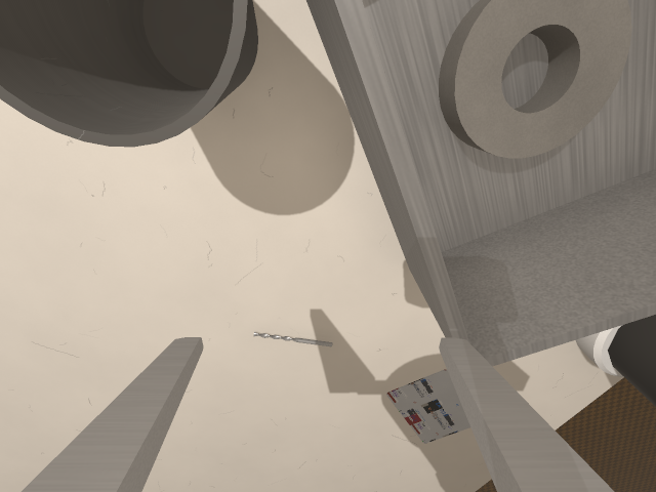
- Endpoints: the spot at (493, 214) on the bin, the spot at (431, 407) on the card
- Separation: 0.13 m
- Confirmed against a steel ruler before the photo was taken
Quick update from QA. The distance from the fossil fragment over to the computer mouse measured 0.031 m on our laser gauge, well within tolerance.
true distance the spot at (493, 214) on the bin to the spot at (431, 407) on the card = 0.13 m
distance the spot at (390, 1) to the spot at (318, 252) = 0.092 m
